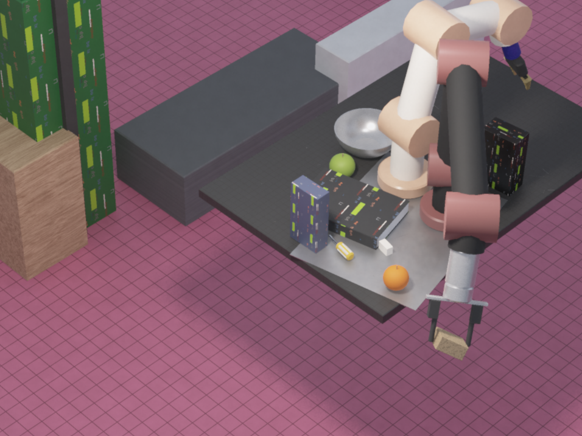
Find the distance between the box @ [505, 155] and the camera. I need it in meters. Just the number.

4.06

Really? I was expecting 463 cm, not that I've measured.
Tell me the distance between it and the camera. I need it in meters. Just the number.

4.06

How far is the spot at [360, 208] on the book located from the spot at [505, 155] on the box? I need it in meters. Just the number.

0.38

